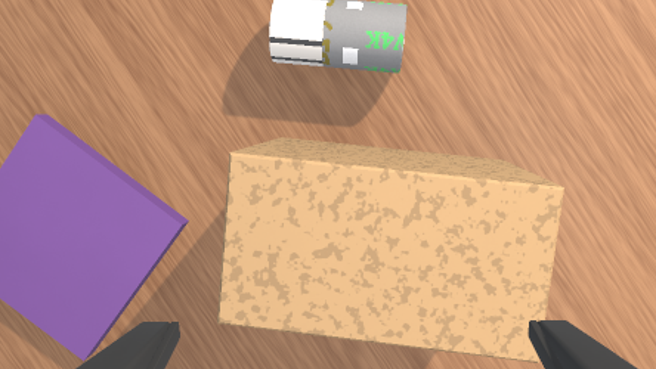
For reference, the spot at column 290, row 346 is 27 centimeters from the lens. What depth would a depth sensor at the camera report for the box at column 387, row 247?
17 centimeters
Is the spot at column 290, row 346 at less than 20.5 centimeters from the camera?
no
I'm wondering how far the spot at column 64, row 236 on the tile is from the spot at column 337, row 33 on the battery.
15.4 centimeters
